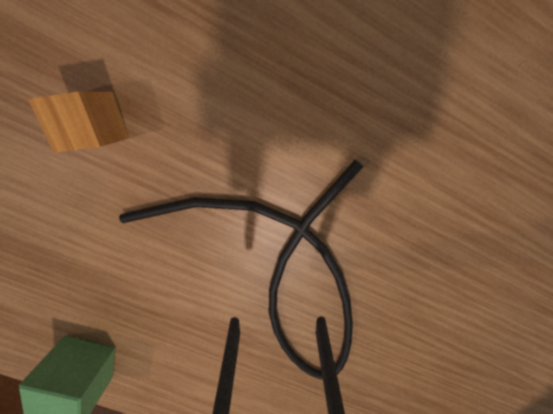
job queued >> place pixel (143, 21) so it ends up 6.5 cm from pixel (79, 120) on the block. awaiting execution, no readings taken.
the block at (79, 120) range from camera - 10.4 cm
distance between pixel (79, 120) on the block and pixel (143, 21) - 4.9 cm
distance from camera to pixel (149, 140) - 12.8 cm
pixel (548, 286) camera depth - 15.4 cm
